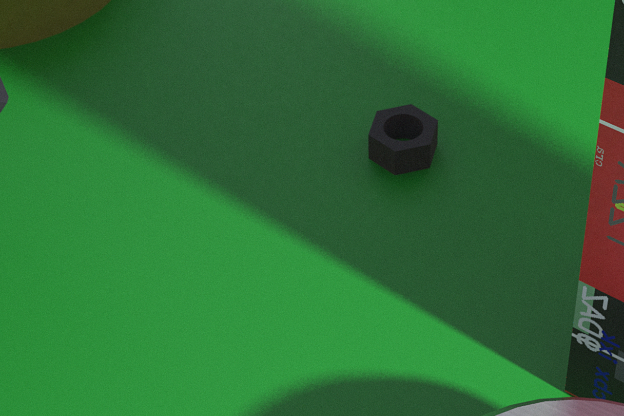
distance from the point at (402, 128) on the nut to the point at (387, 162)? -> 1.6 cm
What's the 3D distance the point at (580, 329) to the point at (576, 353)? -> 1 cm
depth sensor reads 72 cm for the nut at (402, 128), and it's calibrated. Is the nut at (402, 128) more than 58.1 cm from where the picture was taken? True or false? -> true
